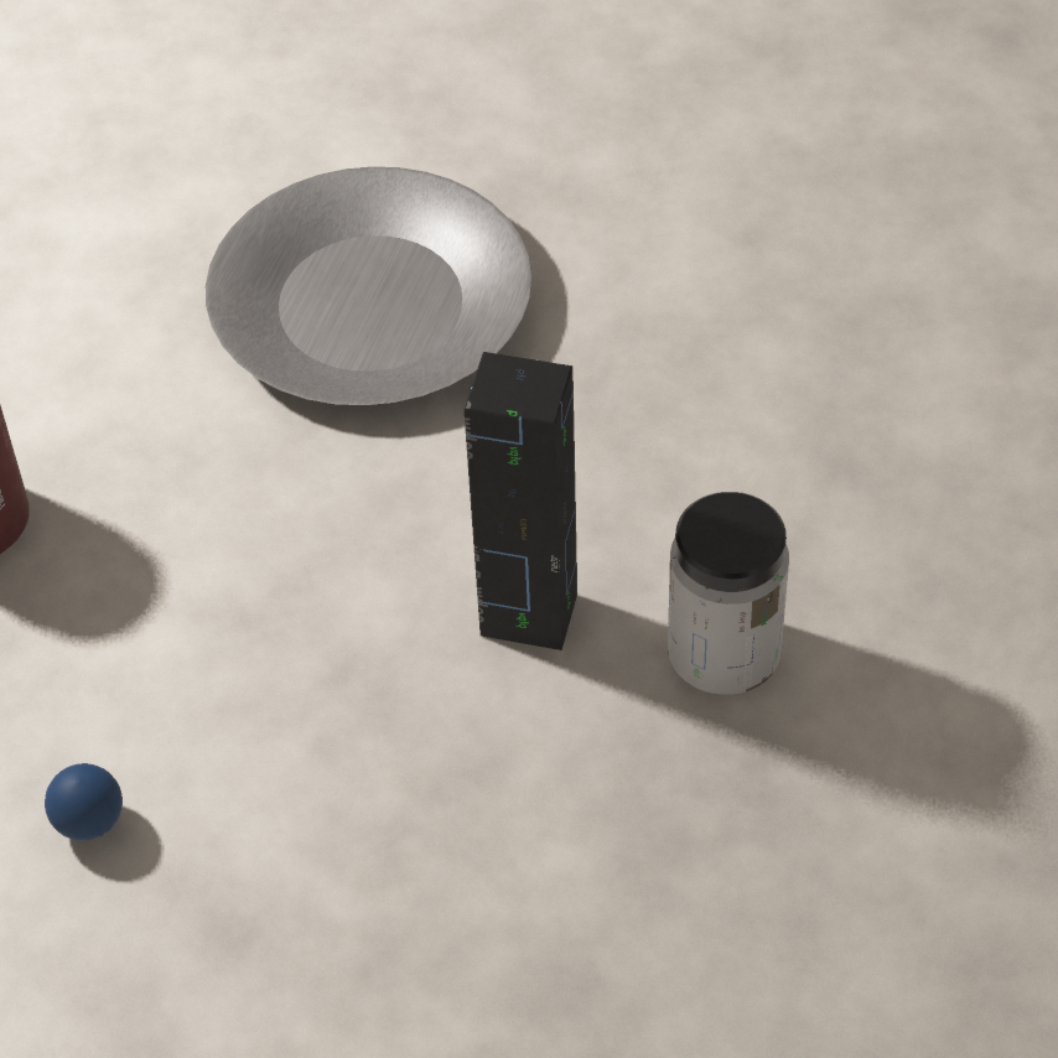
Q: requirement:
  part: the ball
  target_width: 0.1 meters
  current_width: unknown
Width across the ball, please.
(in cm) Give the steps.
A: Distance: about 129.0 cm
Edges: (56, 829), (110, 774)
Size in the image = sqrt((110 - 56)^2 + (829 - 774)^2) = 77 px
Focal length: about 2570 px
True size = distance * size in the image / focal length = 129.0 * 77 / 2570 = 3.9 cm
